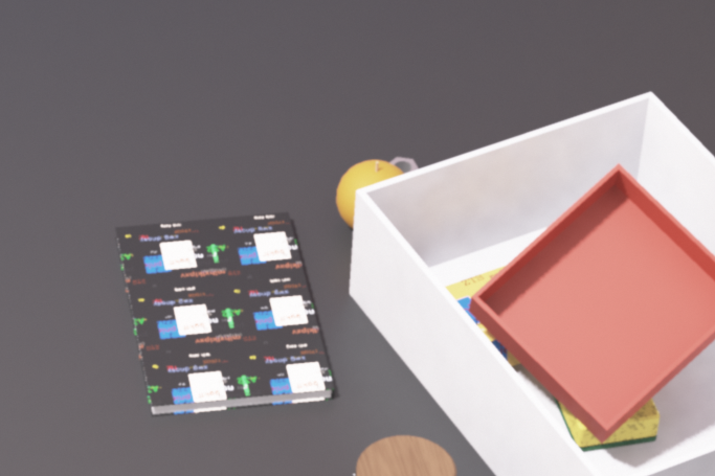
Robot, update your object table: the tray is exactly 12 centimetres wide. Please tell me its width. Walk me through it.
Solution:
Real size = 12.0 cm (your figure)
So the width is 12.0 cm.
